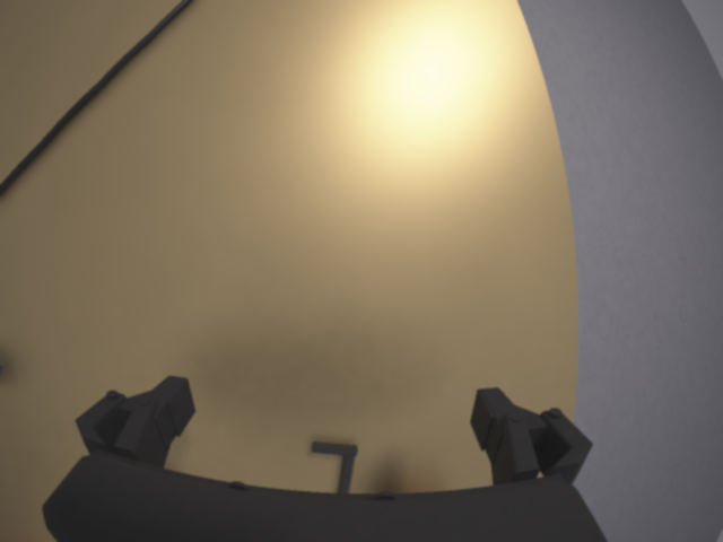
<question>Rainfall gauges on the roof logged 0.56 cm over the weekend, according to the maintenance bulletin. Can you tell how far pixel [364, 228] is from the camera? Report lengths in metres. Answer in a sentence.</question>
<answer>The distance between the lens and pixel [364, 228] is 0.167 m.</answer>
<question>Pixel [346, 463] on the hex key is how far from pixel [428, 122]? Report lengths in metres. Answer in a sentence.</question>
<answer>In the real scene, pixel [346, 463] on the hex key and pixel [428, 122] are separated by 0.184 m, point to point.</answer>
